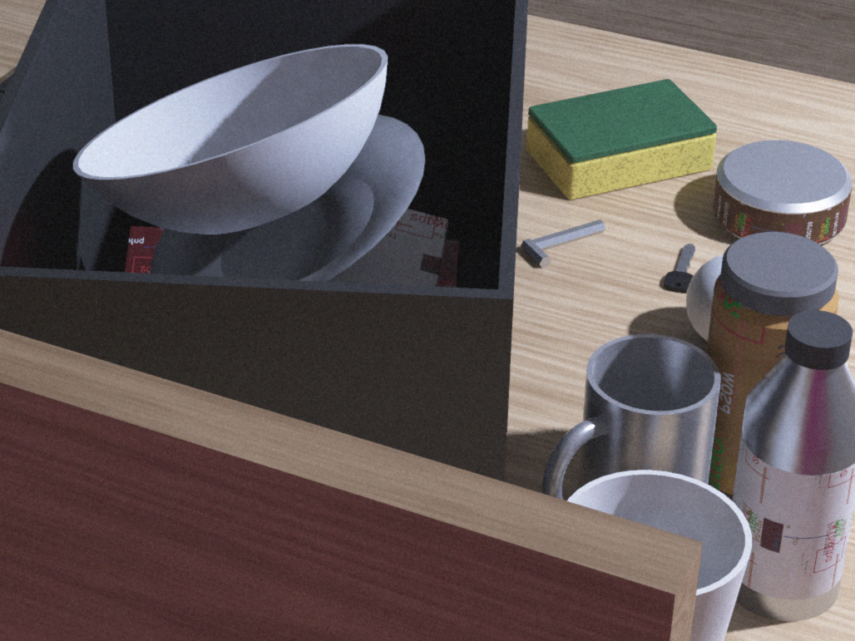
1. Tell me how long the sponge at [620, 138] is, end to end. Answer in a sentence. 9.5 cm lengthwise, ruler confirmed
The stated value is 9.5 cm.
